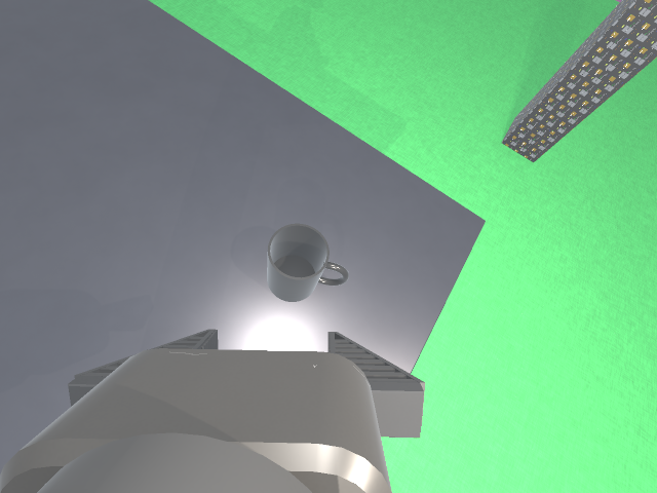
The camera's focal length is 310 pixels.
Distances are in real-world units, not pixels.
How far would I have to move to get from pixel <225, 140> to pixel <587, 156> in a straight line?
2315mm.
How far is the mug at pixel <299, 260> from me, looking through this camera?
483mm.
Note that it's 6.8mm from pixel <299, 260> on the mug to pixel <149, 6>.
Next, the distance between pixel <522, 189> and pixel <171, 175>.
1808mm.
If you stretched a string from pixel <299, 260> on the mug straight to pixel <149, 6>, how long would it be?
6.8mm can't be right. It looks like about 658mm.
